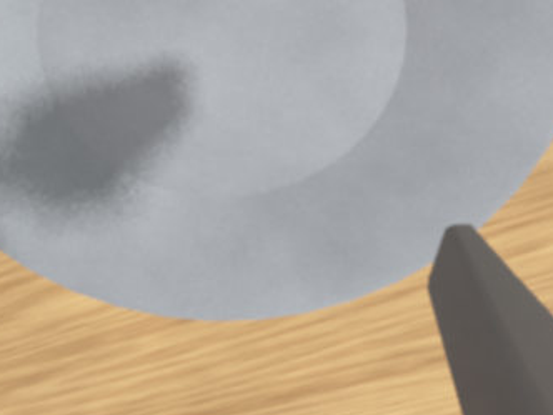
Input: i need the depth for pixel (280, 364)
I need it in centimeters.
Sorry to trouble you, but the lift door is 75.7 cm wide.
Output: about 25.9 cm
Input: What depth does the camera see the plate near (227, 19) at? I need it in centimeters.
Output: about 16.7 cm
